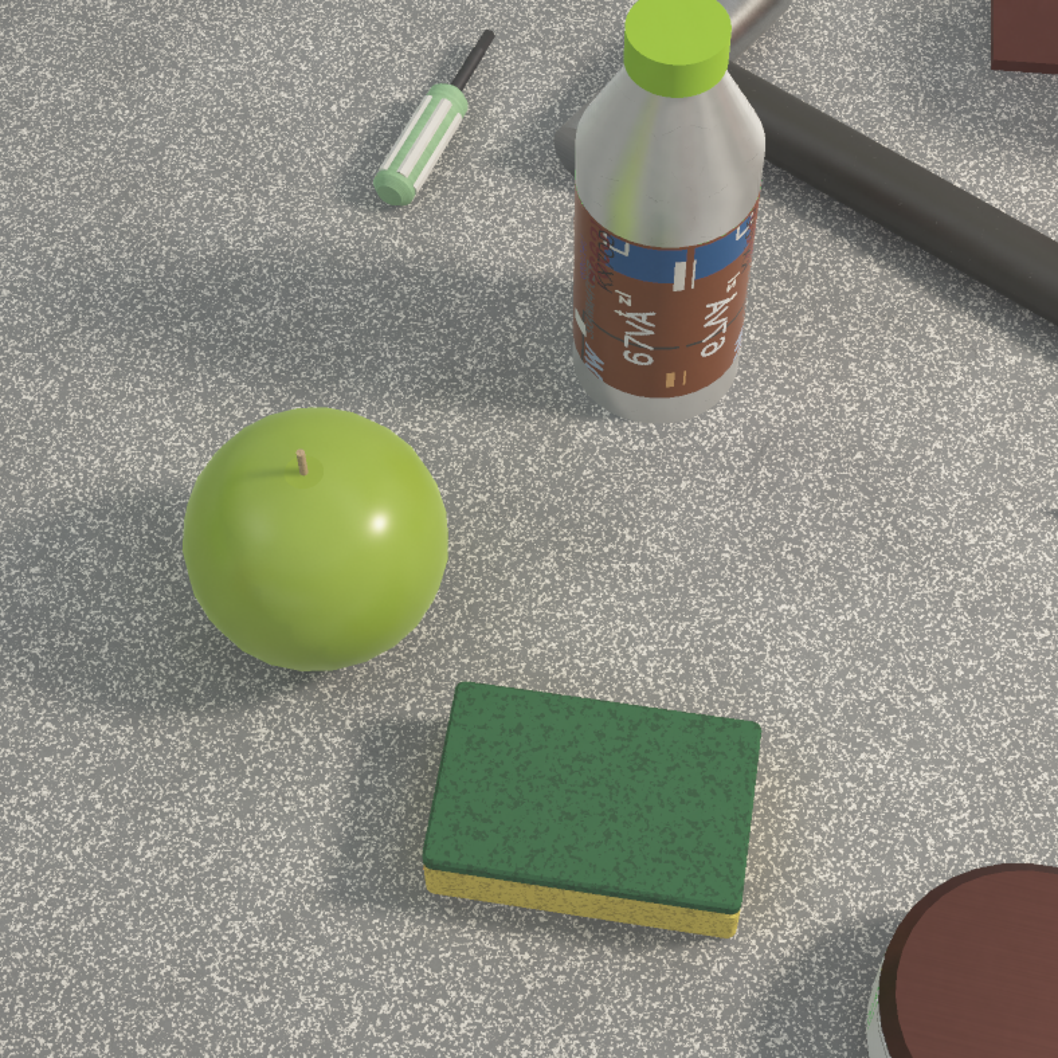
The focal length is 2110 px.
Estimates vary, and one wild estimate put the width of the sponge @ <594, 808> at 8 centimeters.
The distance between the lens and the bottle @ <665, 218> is 62.2 centimeters.
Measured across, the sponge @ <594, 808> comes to 6.3 centimeters.
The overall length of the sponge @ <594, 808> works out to 9.1 centimeters.
